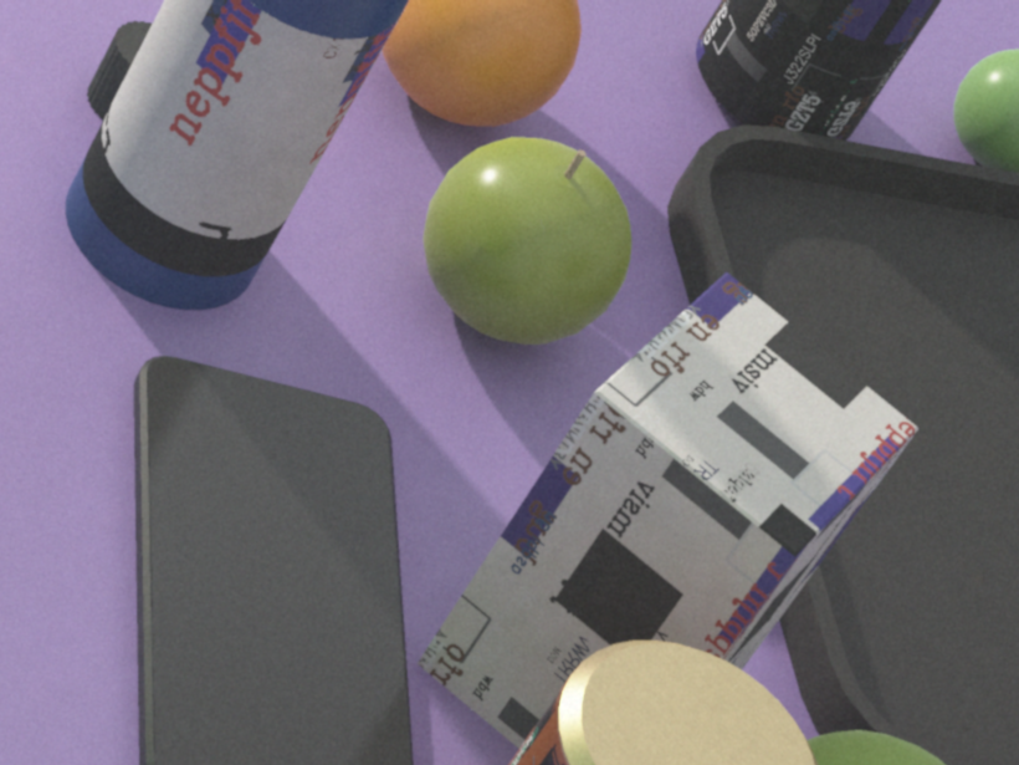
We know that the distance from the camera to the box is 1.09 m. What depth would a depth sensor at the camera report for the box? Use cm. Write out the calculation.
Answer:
Distance = 109.0 cm (as stated)
So the depth is 109.0 cm.
